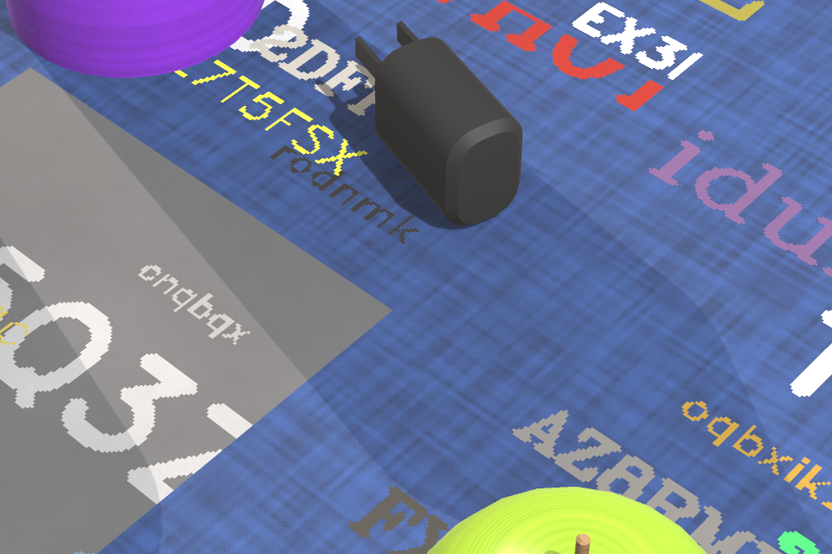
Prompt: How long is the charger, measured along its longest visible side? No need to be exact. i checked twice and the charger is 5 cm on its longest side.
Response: 5 cm end to end.

